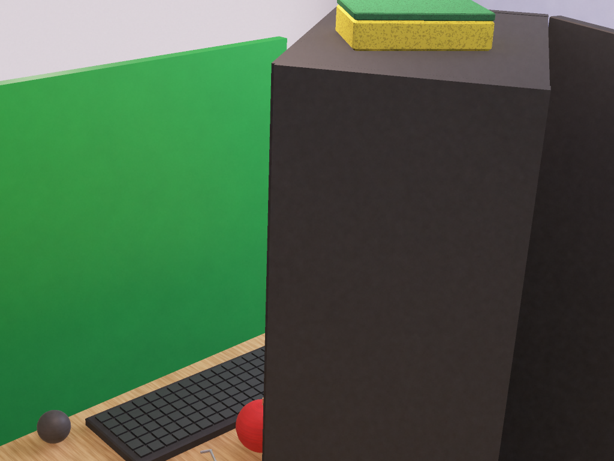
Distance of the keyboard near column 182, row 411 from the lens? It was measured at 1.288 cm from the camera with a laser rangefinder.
It looks closer to 1.288 m, so I'd double-check that 1.288 cm.
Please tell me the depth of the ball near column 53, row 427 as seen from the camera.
I'd estimate 1.217 m.
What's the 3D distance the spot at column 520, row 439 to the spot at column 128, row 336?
I get 0.754 m.
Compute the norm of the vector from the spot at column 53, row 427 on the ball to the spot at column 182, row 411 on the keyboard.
Approximately 0.17 m.
